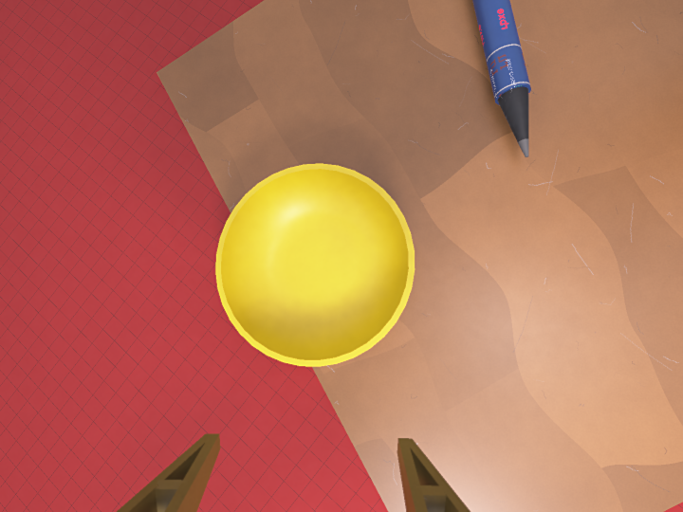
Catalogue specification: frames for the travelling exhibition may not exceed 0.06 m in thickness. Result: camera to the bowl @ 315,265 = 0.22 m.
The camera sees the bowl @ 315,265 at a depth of 0.22 m.
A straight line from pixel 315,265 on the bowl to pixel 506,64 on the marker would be 0.15 m long.
